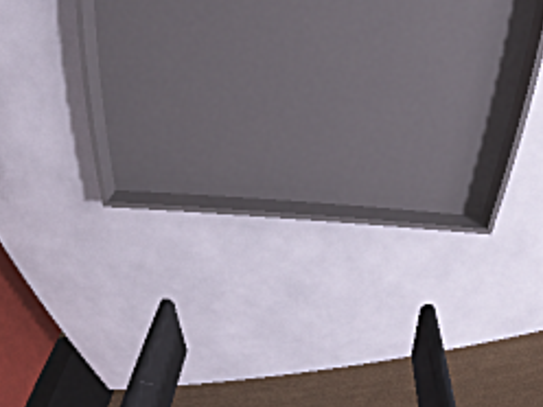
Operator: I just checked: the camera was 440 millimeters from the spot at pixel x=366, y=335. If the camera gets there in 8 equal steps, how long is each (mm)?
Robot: 55 millimeters
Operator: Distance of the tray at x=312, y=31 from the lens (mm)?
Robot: 295 millimeters
